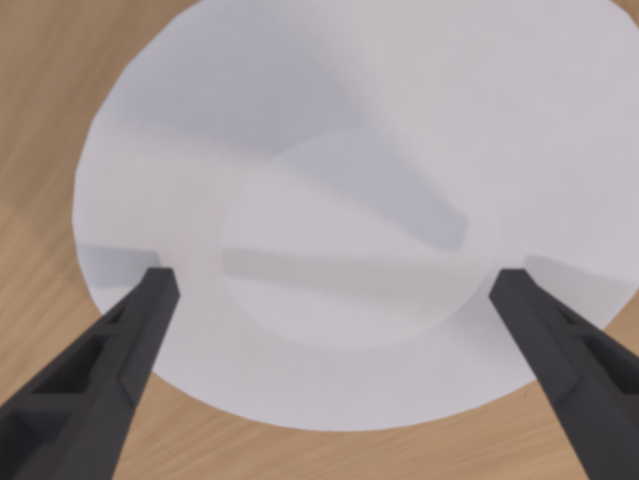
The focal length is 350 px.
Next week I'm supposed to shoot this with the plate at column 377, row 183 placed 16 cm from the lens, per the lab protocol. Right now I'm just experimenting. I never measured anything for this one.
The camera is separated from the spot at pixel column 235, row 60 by 6.7 cm.
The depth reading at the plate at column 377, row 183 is 9.6 cm.
